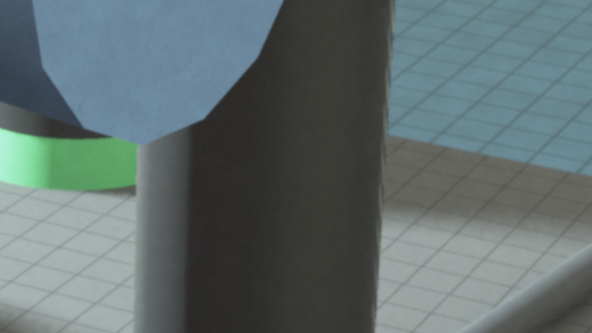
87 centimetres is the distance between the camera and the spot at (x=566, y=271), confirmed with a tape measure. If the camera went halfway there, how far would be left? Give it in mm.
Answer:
435
